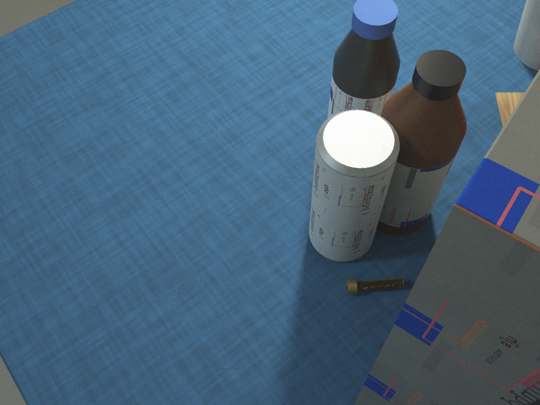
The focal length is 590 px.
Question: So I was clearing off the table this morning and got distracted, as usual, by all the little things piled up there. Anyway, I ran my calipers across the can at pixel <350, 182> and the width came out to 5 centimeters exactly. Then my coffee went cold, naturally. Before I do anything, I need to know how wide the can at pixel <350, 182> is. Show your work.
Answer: Physical size ≈ 5.0 cm (given)
There's nothing to calculate: the width is 5.0 cm.
